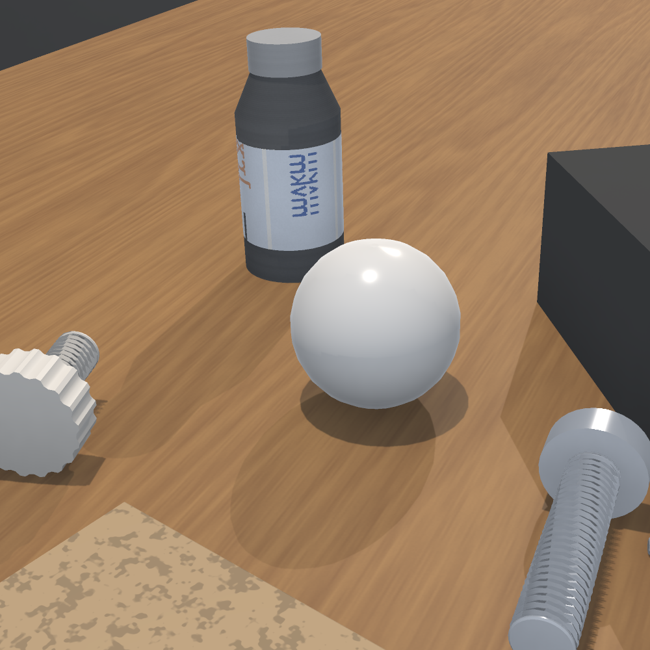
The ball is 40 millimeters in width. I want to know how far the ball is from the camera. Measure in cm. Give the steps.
Actual span ≈ 4.0 cm (from the question)
Edges: (290, 323), (459, 323)
Span in the image = 459 - 290 = 169 px
Focal length ≈ 1030 px
Depth = focal length * actual span / span in the image = 1030 * 4.0 / 169 = 24.4 cm
